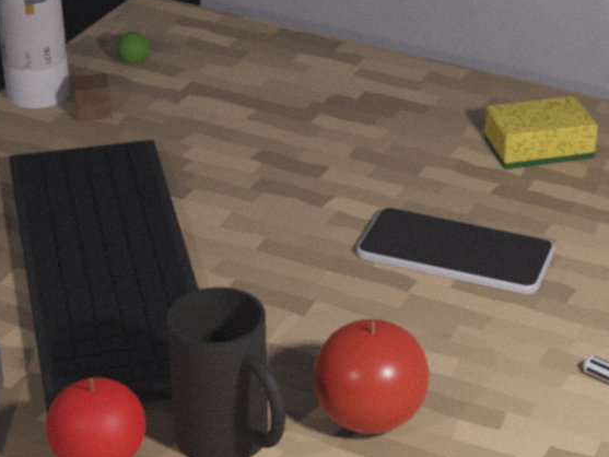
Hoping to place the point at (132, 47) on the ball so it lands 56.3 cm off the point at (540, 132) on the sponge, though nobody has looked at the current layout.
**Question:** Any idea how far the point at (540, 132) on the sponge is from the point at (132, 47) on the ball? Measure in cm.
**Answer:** Roughly 43.3 cm.

